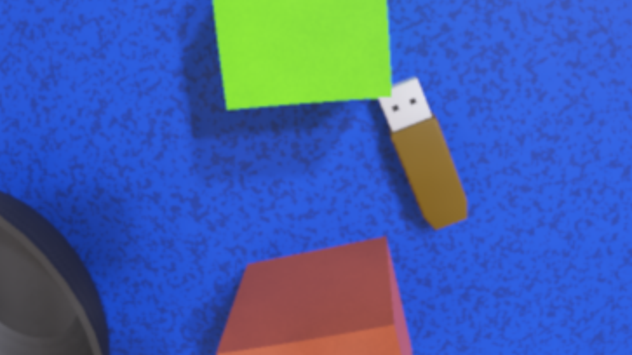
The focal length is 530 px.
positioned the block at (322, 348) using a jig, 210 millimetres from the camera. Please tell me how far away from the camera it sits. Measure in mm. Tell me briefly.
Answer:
I'll go with the given 210 millimetres.
